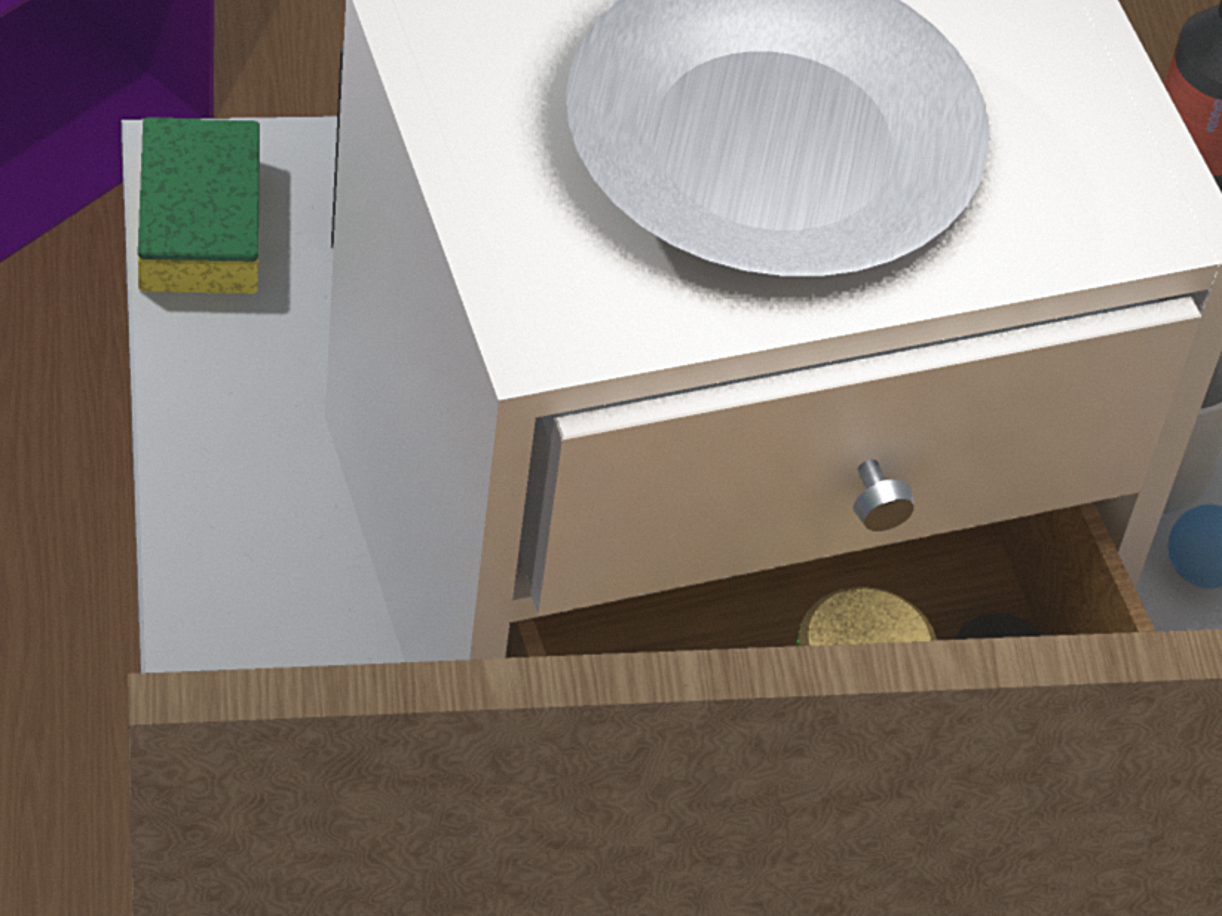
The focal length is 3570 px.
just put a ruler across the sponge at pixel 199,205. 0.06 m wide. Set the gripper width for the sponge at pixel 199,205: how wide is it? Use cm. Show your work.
True size = 6.0 cm, as given
There's nothing to calculate: the width is 6.0 cm.
